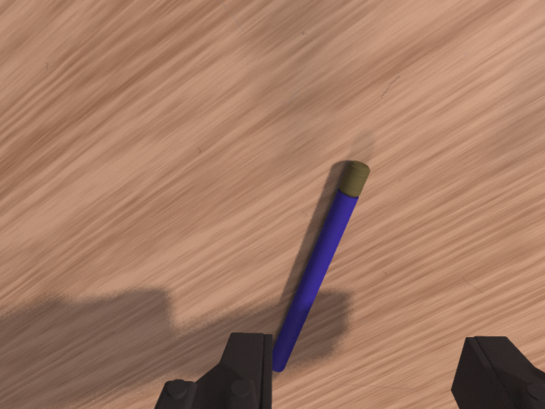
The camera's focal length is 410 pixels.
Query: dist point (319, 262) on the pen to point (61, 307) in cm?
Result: About 10.6 cm
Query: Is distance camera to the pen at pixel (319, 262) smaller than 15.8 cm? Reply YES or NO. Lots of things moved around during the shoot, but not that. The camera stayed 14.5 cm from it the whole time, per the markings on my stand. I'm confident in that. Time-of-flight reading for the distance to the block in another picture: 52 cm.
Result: YES
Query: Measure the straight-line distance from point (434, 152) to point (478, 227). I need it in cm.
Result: About 3.5 cm
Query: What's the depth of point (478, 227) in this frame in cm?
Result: About 14.7 cm
